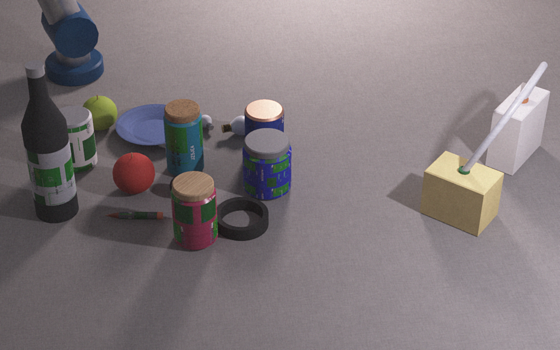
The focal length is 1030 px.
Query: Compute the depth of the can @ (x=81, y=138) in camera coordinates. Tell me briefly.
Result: It's roughly 1.89 metres from the lens.
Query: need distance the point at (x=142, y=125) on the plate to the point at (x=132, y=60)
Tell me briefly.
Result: Just about 0.27 metres.
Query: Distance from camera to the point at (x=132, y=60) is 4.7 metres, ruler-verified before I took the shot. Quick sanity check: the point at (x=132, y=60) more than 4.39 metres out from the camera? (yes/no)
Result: yes
